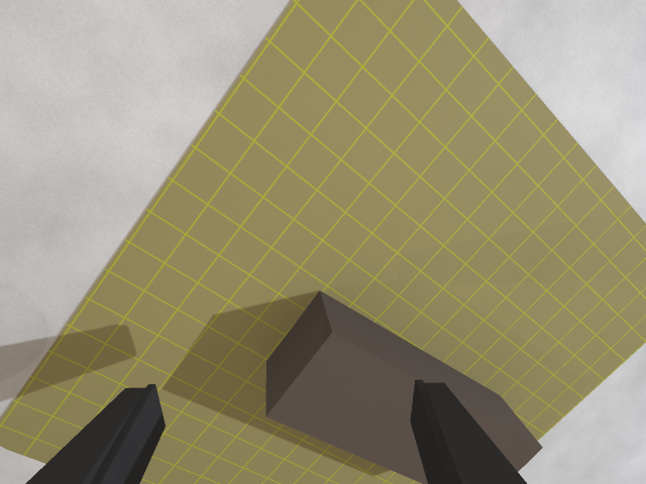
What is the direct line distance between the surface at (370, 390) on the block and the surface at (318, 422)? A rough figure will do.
0.03 m
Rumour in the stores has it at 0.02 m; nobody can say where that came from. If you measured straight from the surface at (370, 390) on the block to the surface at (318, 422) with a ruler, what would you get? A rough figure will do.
0.03 m
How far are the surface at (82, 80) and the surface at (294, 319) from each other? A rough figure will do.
0.13 m
